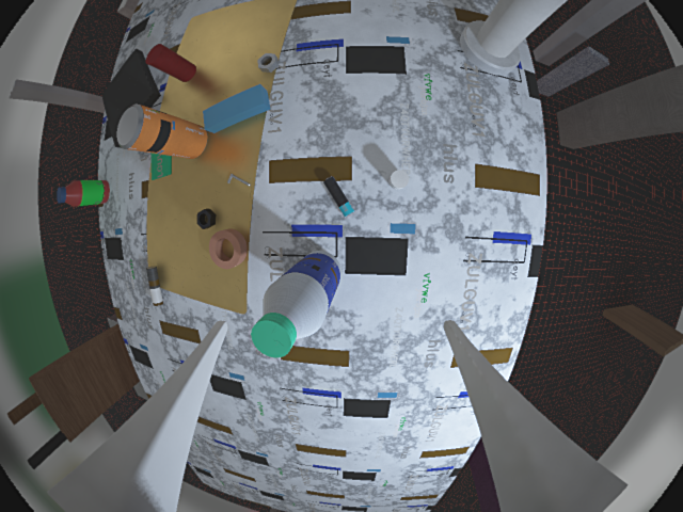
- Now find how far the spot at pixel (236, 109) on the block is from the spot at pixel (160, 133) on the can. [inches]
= 4.1
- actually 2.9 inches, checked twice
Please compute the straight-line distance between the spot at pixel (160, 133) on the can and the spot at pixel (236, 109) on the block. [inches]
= 2.9
